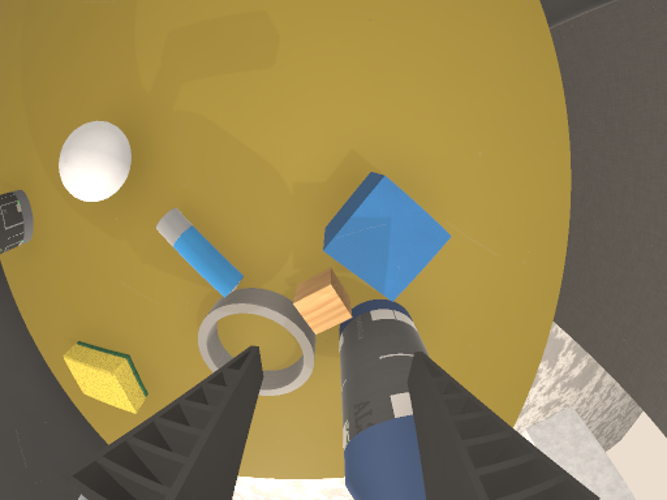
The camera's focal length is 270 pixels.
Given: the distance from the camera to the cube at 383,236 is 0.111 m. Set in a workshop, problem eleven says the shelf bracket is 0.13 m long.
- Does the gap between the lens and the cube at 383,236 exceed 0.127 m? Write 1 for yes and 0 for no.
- 0
